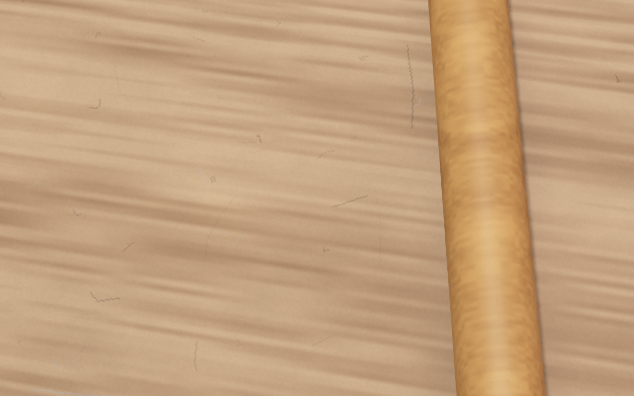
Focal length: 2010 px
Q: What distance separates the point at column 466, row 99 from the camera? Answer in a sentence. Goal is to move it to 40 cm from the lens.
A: The camera is separated from the point at column 466, row 99 by 60 cm.
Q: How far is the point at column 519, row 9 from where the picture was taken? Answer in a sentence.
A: Seen from the camera, the point at column 519, row 9 lies at a depth of 64.3 cm.
